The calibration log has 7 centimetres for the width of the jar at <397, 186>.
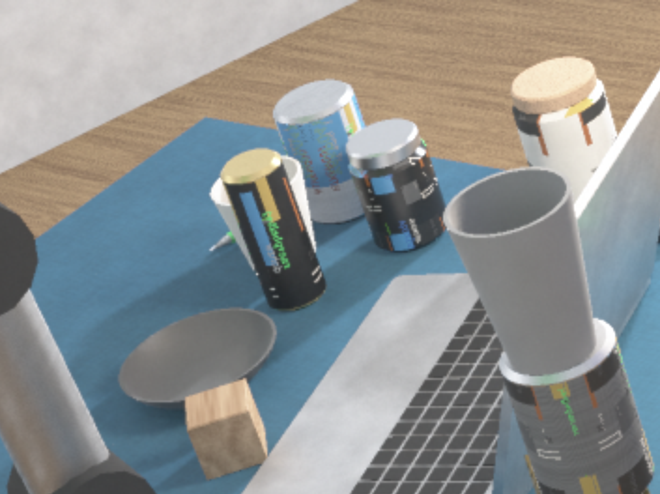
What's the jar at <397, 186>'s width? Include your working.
Real size = 7.0 cm, as given
There's nothing to calculate: the width is 7.0 cm.
